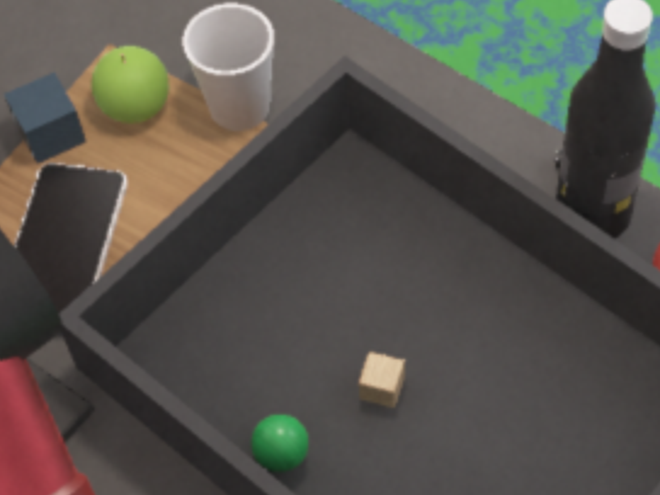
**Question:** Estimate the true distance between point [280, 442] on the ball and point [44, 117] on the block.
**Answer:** ~33.4 centimetres

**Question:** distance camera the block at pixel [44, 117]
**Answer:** ~117.5 centimetres

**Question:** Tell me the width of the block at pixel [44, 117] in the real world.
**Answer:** ~4.4 centimetres

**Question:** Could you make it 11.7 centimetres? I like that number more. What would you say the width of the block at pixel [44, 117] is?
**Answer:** ~4.4 centimetres

